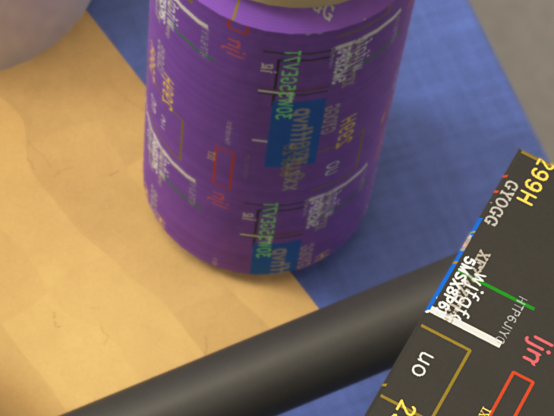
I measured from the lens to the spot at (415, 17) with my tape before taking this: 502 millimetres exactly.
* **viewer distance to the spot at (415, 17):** 502 millimetres
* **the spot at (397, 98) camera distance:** 490 millimetres
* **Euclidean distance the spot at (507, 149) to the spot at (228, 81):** 109 millimetres
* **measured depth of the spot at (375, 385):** 453 millimetres
